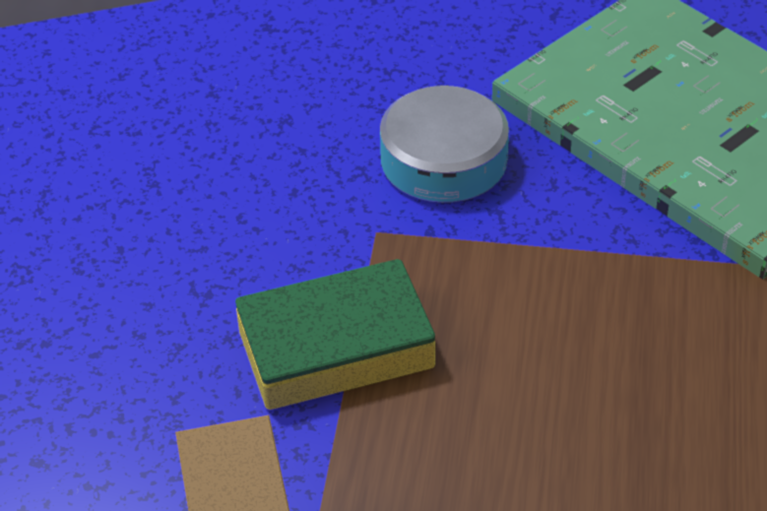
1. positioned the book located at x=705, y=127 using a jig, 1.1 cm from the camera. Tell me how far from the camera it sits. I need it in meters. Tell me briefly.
It looks closer to 1.115 m, so I'd double-check that 1.1 cm.
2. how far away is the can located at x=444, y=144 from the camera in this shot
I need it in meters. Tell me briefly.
I'd say 1.074 m.
